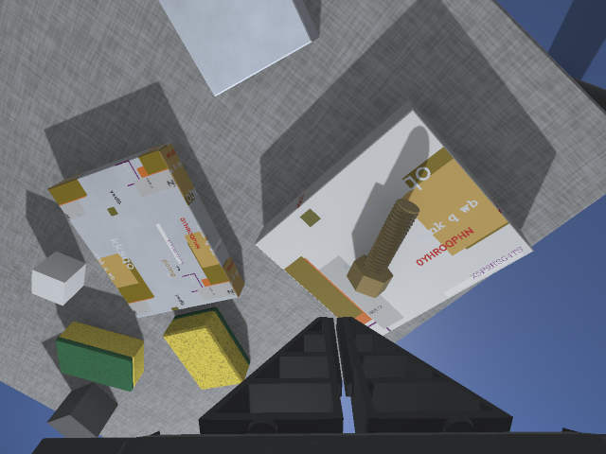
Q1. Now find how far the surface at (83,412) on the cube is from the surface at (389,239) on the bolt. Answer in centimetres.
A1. 49.4

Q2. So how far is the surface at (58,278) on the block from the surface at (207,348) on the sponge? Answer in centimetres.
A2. 17.6

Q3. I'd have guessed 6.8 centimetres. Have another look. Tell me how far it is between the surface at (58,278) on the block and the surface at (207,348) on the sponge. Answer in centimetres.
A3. 17.6

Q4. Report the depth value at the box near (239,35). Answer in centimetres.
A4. 26.4

